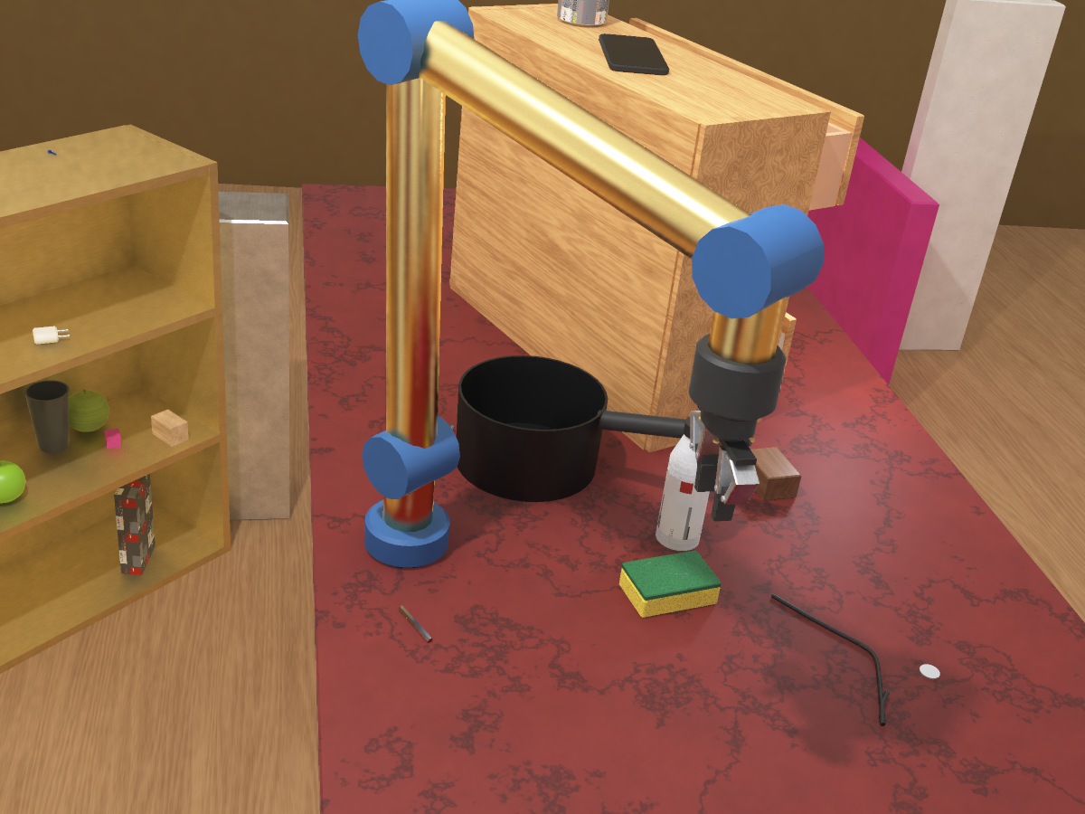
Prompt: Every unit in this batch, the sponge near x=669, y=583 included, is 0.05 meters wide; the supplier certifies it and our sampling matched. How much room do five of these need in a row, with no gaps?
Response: 0.25 meters

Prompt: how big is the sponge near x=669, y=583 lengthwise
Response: 0.08 meters

